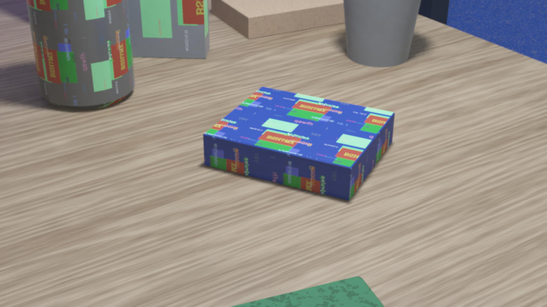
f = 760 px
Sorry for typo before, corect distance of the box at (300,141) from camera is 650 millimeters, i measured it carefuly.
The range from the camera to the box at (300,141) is 650 millimeters.
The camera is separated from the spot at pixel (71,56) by 743 millimeters.
